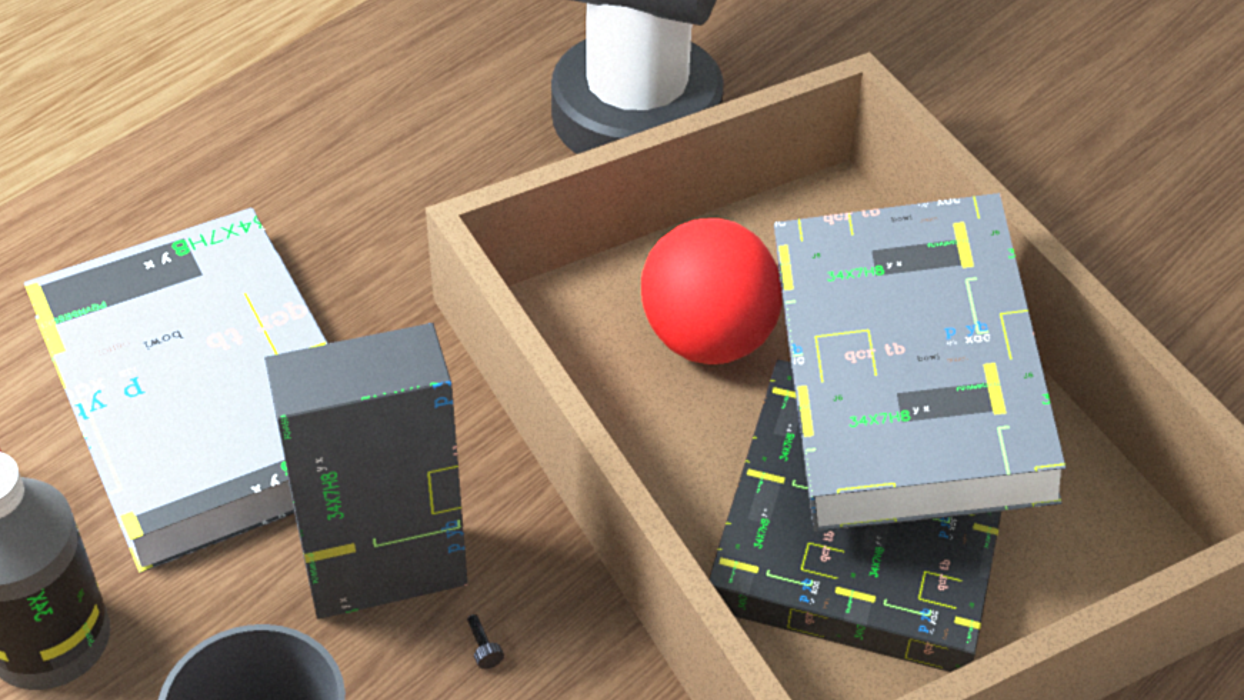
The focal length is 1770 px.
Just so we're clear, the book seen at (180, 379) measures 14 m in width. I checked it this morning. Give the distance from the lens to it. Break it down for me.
14 m can't be right, so I'll go by the picture.
True span ≈ 14.0 cm
Endpoints: (81, 428), (321, 335)
Span in the image = √((321 - 81)² + (428 - 335)²) = 257 px
Depth = focal length × true span / span in the image = 1770 × 14.0 / 257 = 96.4 cm
